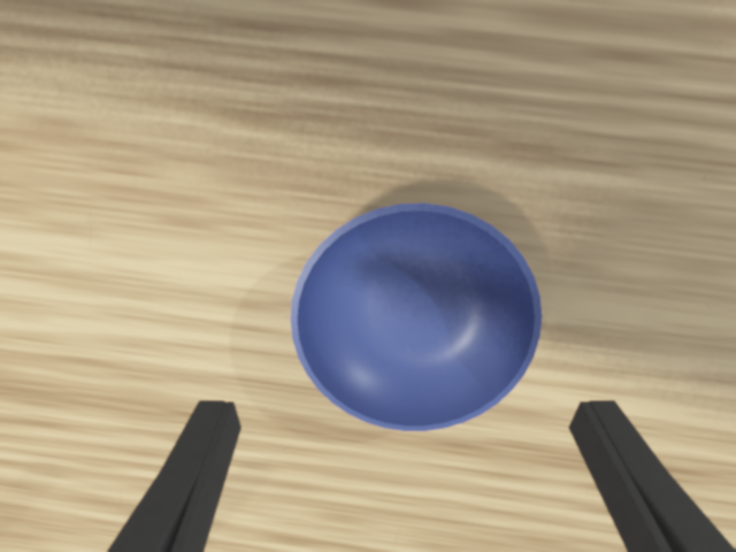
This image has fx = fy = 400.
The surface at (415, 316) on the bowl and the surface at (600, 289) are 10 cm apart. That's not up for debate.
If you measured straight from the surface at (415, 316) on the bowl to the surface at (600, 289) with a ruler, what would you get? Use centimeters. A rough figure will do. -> 10 cm
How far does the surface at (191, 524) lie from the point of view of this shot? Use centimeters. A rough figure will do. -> 9 cm
